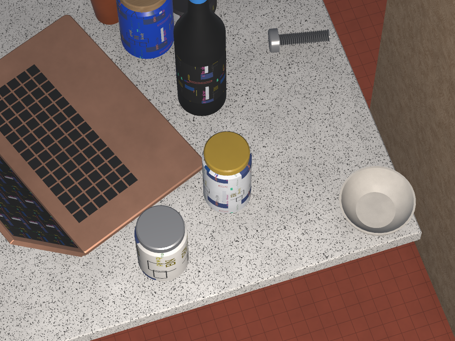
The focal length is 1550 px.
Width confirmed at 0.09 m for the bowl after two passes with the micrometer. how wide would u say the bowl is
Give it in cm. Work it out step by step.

Real size ≈ 9.0 cm (given)
Answer: 9.0 cm
